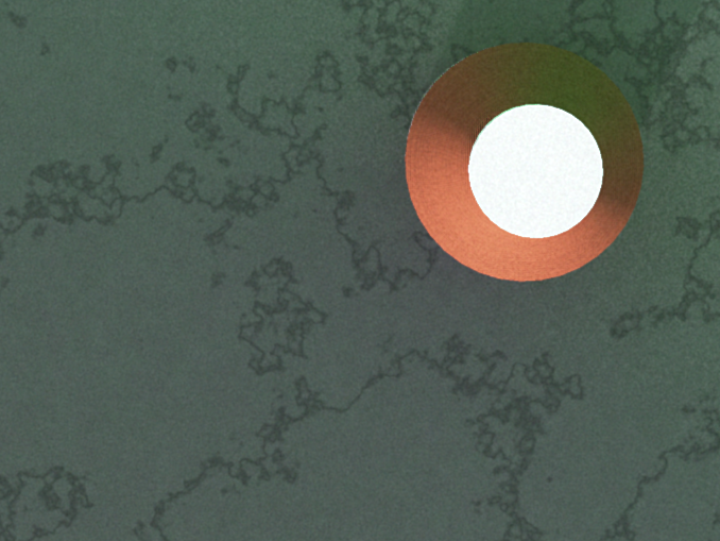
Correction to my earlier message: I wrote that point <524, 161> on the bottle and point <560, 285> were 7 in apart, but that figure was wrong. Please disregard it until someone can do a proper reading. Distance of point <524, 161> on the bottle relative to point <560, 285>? ~9.3 in
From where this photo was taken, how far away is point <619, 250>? ~41.5 in
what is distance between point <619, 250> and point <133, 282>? ~5.6 in
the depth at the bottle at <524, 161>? ~32.4 in
